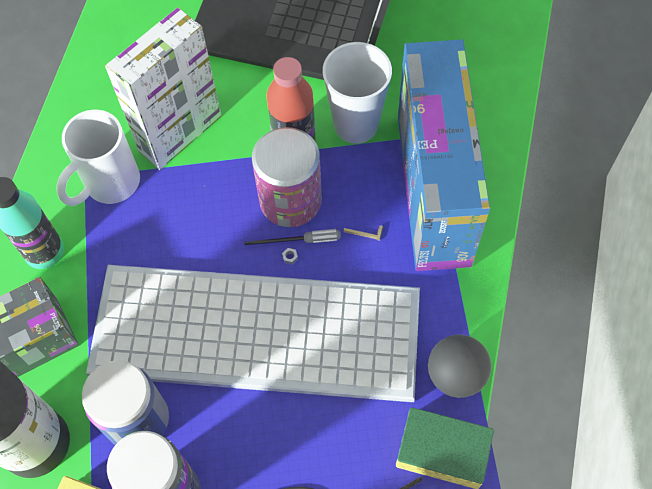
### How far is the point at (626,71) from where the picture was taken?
It's about 224.2cm away.

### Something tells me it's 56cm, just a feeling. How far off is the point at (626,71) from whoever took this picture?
It's roughly 224.2cm from the lens.

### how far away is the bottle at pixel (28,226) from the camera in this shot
I'd say 99.6cm.

